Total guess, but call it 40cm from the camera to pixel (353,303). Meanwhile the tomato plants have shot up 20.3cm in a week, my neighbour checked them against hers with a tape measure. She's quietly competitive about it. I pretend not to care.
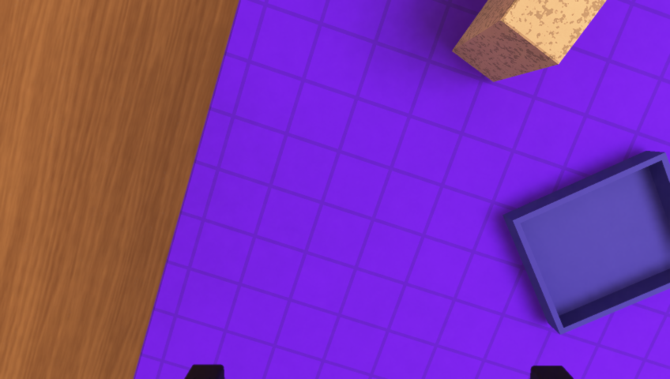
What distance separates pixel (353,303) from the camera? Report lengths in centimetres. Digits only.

33.1

